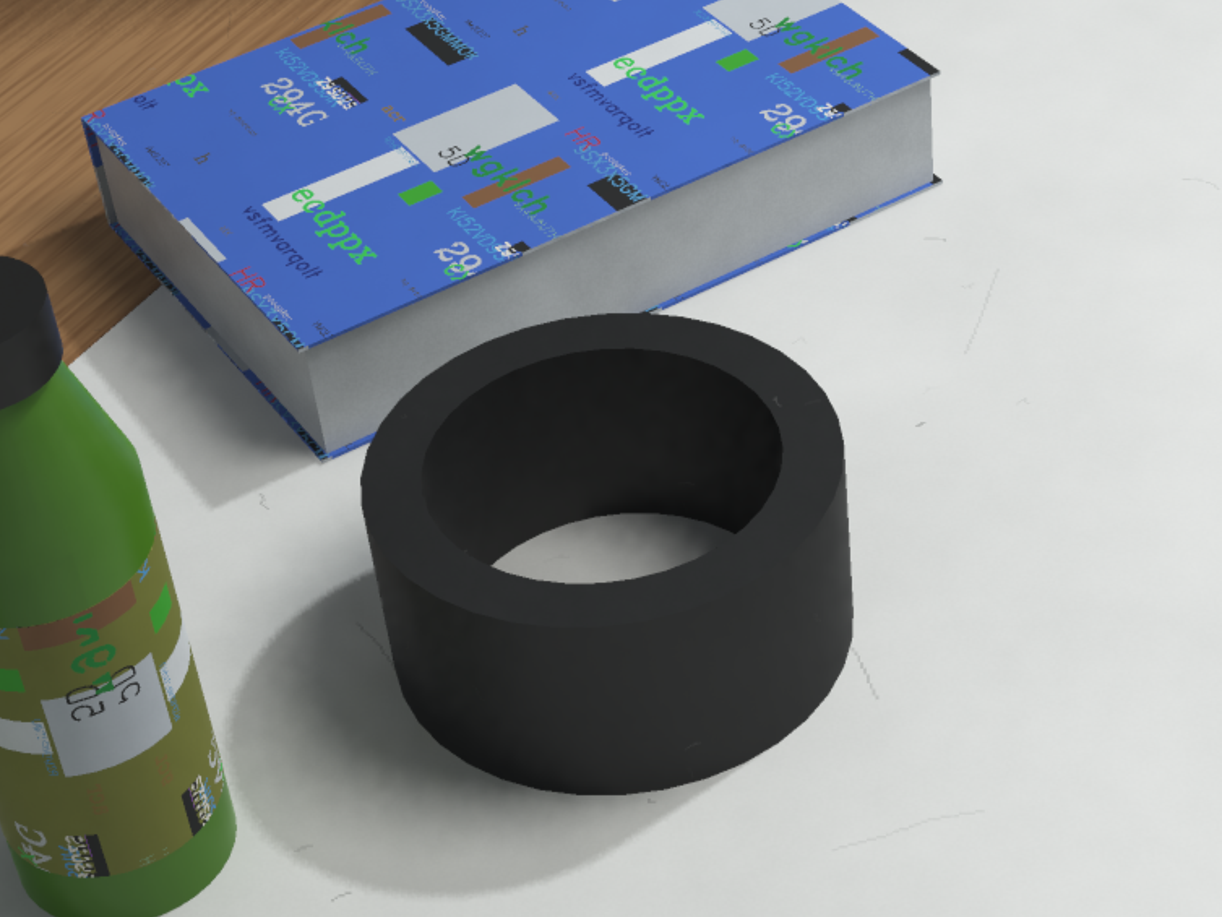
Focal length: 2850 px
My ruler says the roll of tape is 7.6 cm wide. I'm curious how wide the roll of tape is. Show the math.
True size ≈ 7.6 cm (your figure)
Answer: 7.6 cm
